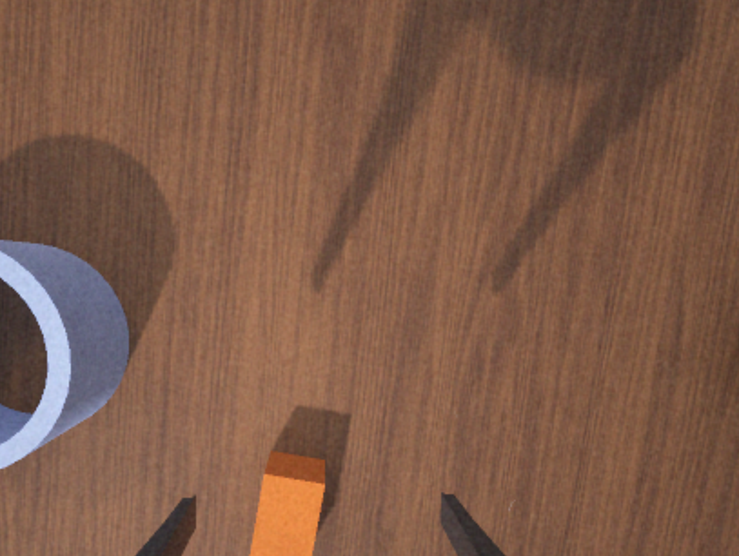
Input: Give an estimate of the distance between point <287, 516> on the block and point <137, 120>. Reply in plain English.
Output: The distance is about 196 mm.
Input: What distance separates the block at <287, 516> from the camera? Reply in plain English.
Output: The block at <287, 516> sits about 177 mm away.
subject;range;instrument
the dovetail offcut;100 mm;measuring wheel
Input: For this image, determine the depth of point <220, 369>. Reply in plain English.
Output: Somewhere near 197 mm.
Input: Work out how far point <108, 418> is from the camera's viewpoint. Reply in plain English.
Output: 190 mm or so.
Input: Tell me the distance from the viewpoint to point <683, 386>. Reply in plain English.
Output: I'd estimate 224 mm.
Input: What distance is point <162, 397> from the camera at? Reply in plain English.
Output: Looks like 193 mm.
